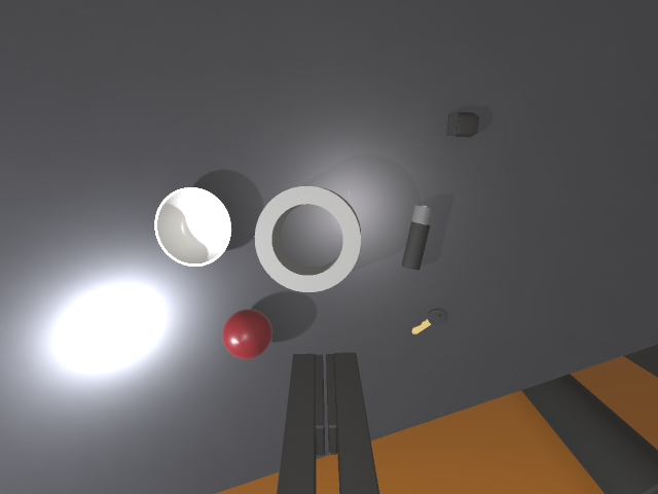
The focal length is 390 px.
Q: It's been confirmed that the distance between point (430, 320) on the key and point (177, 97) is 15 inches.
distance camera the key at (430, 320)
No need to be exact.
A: Depth: 18 inches.
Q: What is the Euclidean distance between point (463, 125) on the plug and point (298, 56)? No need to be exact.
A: 7 inches
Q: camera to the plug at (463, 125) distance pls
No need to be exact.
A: The depth is 16 inches.
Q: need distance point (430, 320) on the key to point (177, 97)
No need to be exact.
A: I get 15 inches.
